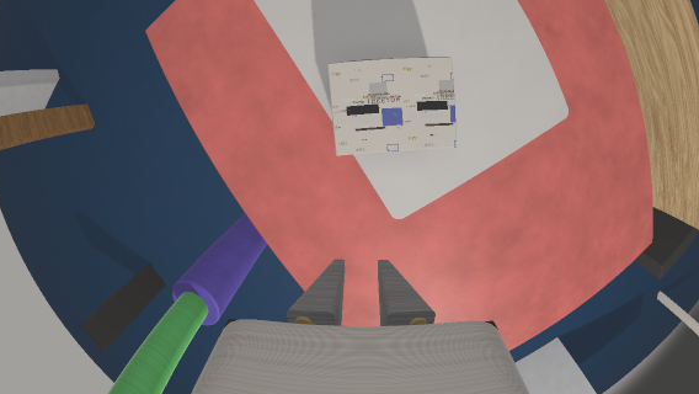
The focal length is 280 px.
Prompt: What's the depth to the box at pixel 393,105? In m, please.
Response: Approximately 0.22 m.

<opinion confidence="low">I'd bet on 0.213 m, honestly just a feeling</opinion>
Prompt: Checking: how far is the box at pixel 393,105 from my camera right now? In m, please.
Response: It's about 0.22 m away.

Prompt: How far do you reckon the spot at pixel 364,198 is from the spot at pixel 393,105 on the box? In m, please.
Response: Around 0.133 m.

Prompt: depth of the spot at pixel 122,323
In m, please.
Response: 1.091 m.

